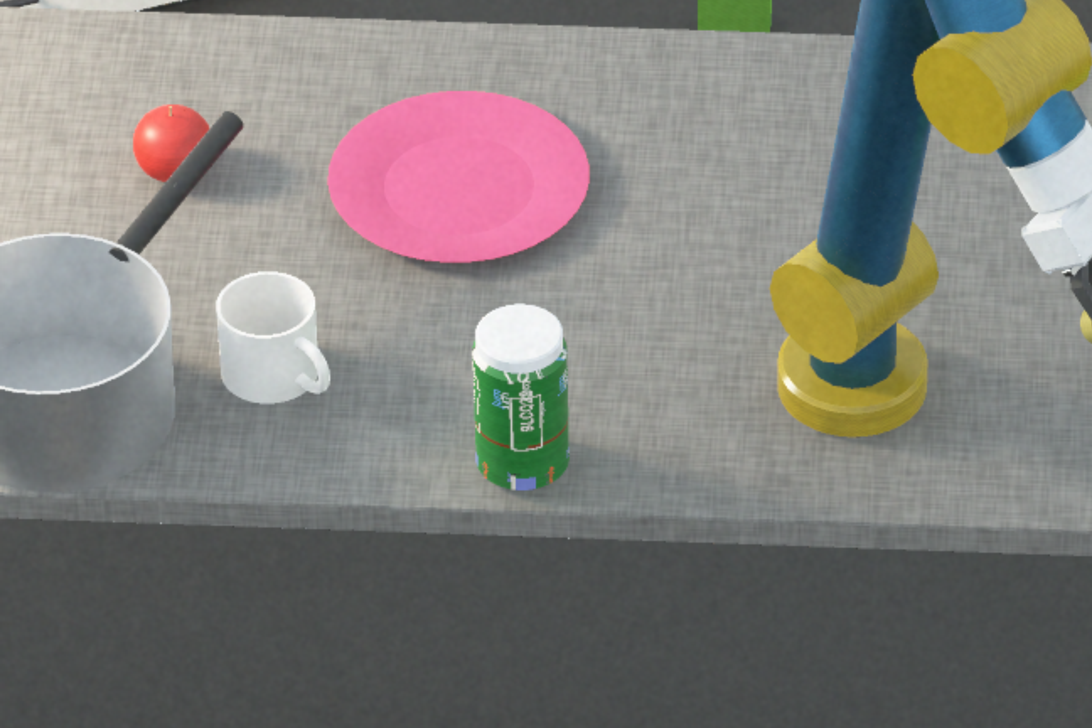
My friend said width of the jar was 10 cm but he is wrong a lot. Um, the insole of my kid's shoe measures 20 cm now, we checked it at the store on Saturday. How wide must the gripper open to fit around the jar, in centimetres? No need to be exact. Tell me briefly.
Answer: Somewhere near 8 cm.
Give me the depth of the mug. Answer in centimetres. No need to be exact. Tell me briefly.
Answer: About 550 cm from the camera.
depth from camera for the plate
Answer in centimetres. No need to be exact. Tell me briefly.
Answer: It's 576 cm away.
